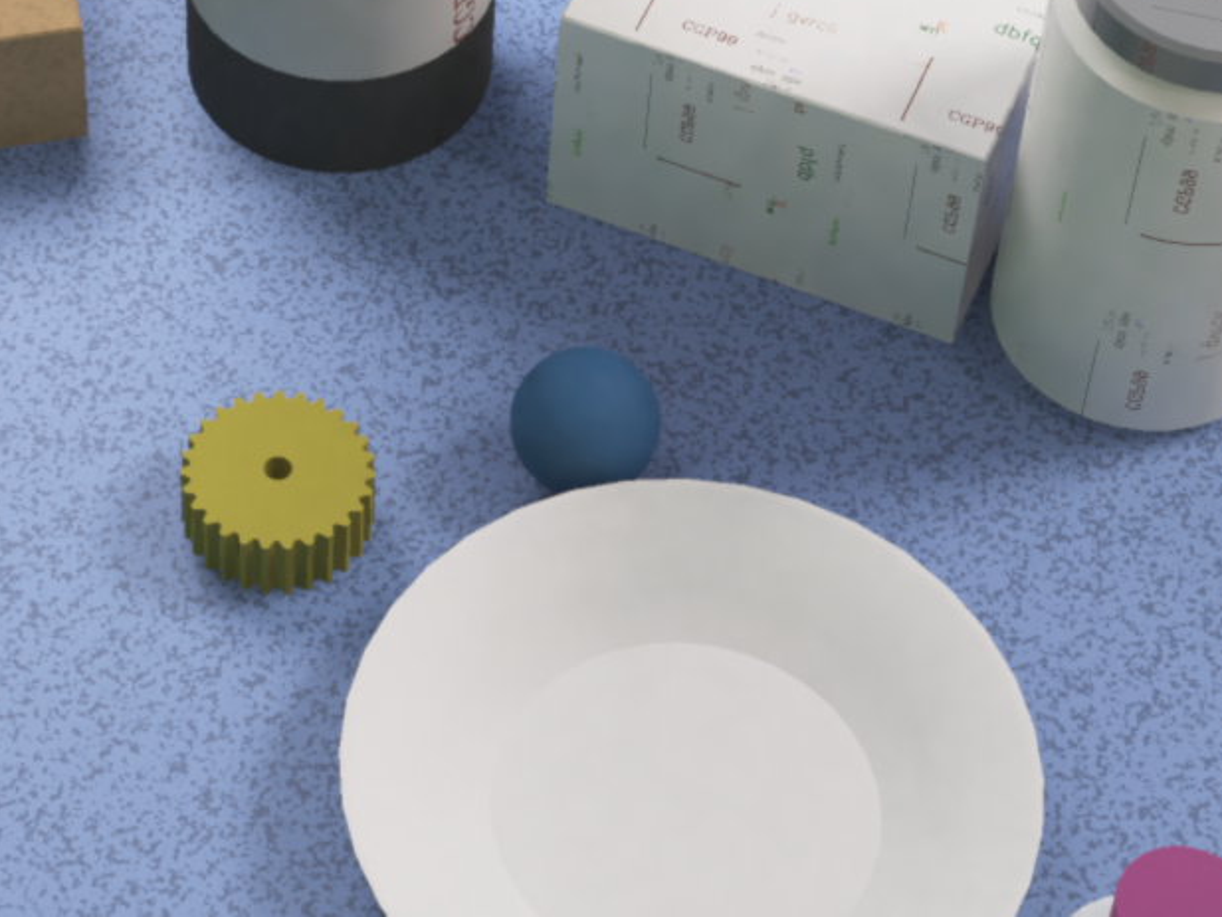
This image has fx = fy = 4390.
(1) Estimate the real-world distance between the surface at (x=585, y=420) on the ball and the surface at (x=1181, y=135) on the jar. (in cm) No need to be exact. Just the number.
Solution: 17
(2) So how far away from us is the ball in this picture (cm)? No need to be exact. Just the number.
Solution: 113
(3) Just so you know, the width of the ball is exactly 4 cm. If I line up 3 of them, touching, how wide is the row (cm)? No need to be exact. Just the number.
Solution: 12
